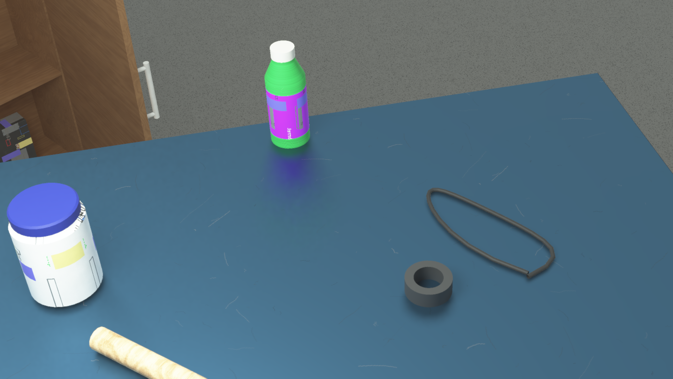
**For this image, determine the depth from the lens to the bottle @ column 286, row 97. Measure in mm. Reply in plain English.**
Depth: 1209 mm.

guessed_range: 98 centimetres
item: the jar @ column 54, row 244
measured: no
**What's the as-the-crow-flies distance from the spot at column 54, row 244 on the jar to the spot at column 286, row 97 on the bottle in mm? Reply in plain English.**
353 mm

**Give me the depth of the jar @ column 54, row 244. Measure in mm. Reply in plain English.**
996 mm.

